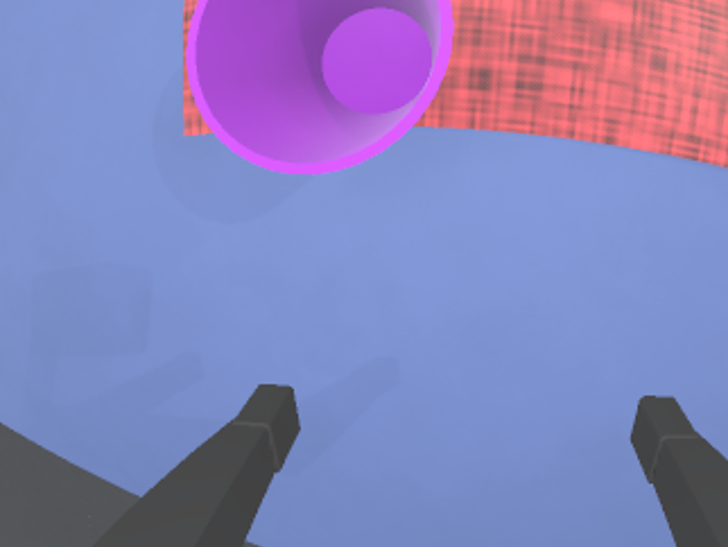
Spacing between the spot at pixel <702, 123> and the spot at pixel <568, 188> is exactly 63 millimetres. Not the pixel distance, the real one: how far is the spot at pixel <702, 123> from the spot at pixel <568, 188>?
I'll go with the given 63 millimetres.
